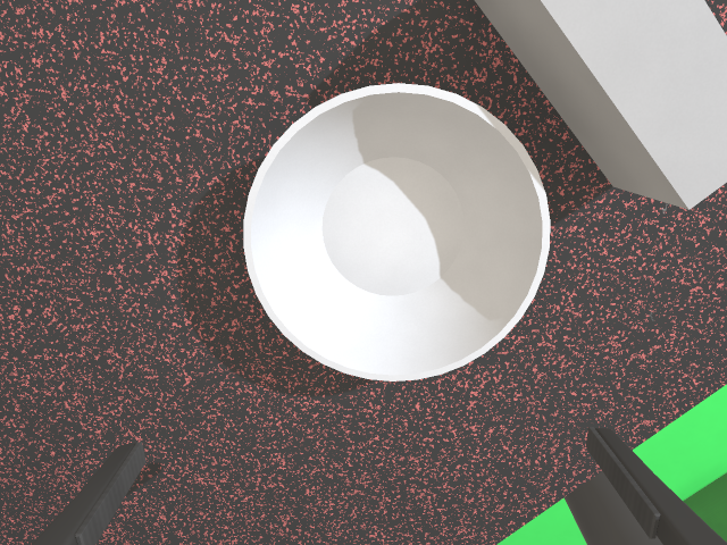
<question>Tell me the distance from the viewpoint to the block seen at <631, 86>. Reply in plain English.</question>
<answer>The block seen at <631, 86> sits 15.1 centimetres from the camera.</answer>
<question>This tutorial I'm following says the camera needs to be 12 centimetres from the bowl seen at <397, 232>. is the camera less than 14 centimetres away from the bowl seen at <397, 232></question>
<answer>No</answer>
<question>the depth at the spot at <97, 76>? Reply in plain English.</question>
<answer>The z-distance from the camera to the spot at <97, 76> is 20.5 centimetres.</answer>
